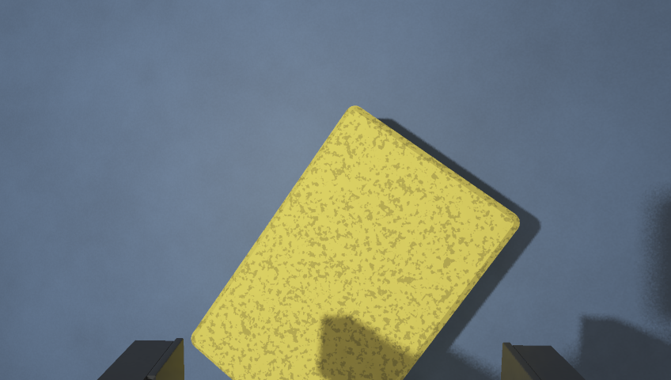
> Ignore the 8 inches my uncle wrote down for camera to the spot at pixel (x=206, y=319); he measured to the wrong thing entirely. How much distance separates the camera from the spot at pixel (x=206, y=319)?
Roughly 7.1 inches
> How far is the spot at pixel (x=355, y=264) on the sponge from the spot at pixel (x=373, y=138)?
Roughly 1.6 inches
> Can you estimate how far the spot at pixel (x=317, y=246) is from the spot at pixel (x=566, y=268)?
Roughly 3.5 inches
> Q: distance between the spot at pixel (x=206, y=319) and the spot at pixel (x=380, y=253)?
Roughly 2.7 inches
